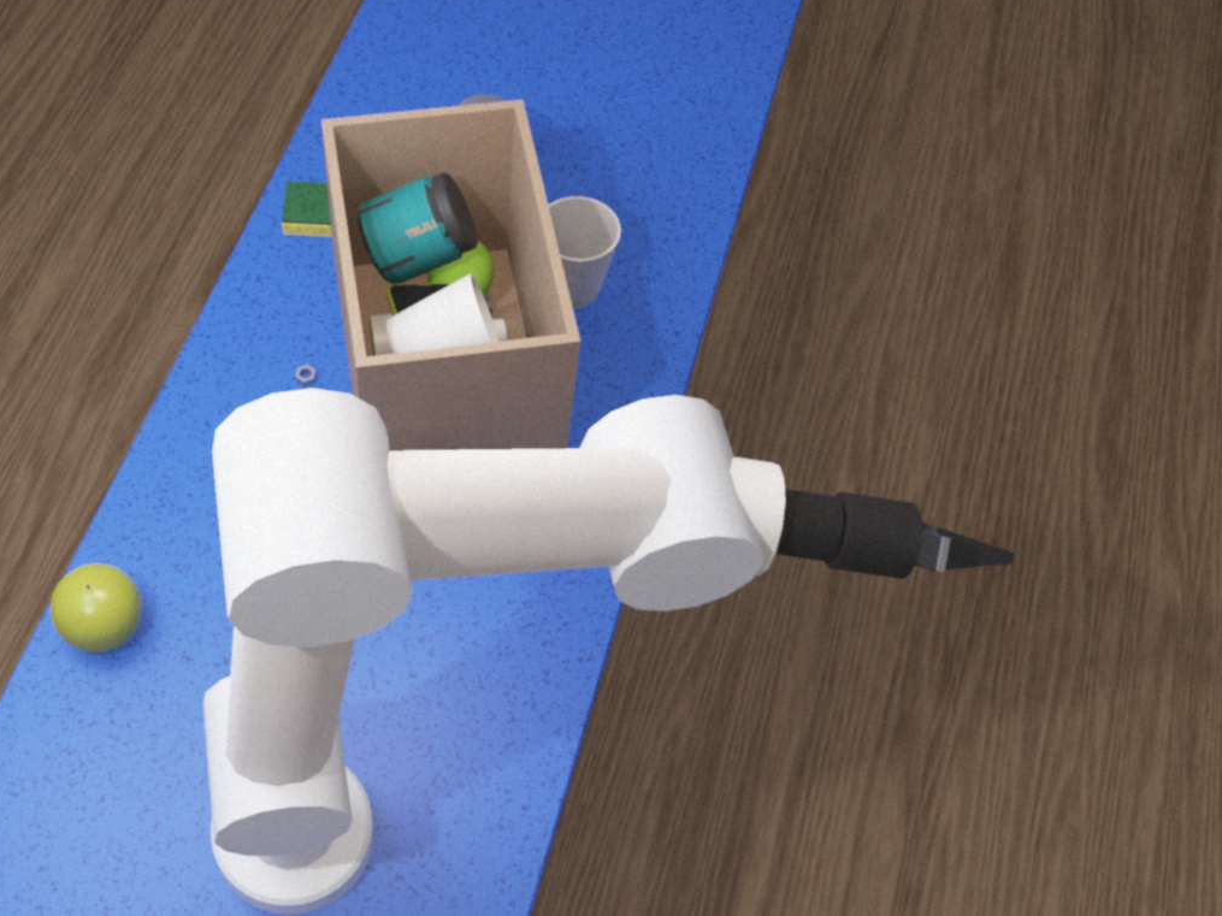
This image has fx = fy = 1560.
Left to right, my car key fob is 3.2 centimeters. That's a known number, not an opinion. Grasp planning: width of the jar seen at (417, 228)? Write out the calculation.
Depth ~ 154.4 cm
Edge pixels: (366, 250), (468, 206)
Size in pixels = sqrt((468 - 366)**2 + (250 - 206)**2) = 111 px
Real size = depth * size in pixels / focal length = 154.4 * 111 / 1560 = 11.0 cm
